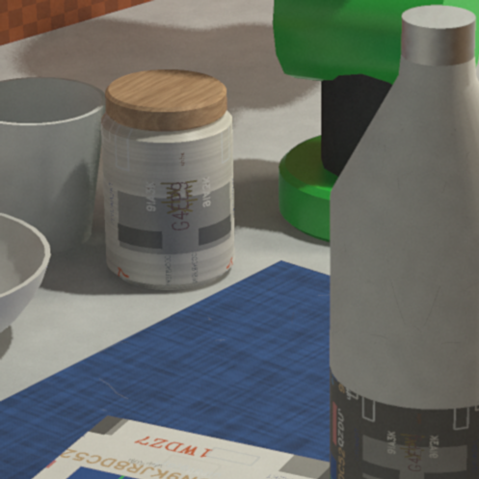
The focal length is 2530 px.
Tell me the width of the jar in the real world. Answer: 7.7 centimetres
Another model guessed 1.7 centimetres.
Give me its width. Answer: 7.7 centimetres
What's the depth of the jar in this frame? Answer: 149.8 centimetres
